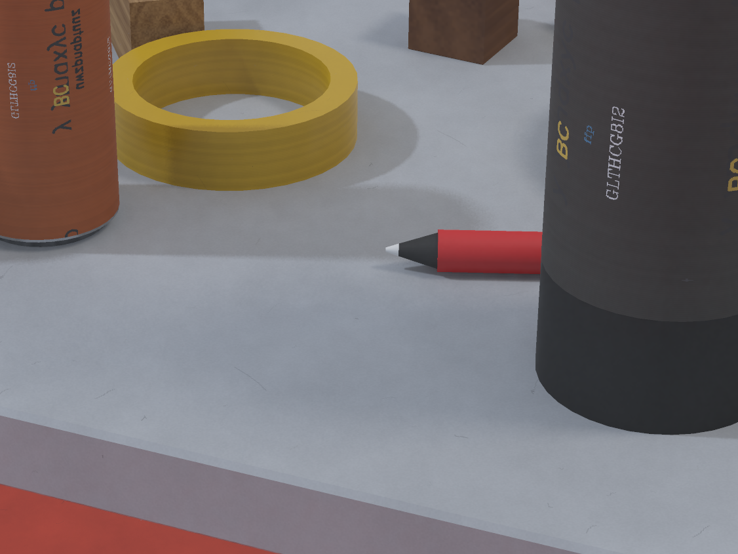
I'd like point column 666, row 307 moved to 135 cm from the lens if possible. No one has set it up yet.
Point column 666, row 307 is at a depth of 63 cm.
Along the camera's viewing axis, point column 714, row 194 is 62 cm out.
